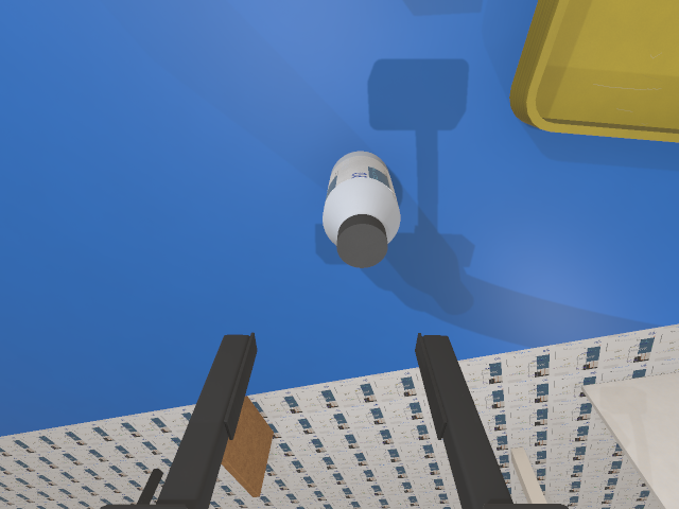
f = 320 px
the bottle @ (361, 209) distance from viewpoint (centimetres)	19.6
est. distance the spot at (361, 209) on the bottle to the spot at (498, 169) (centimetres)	15.3
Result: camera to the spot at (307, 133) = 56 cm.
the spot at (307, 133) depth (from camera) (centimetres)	56
